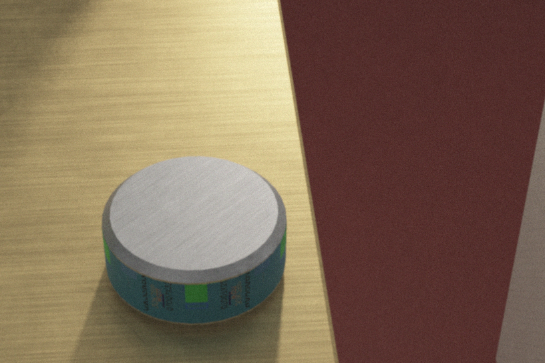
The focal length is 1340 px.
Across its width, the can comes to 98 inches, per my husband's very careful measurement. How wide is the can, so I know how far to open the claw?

It looks closer to 3.3 inches, so I'd double-check that 98 inches.

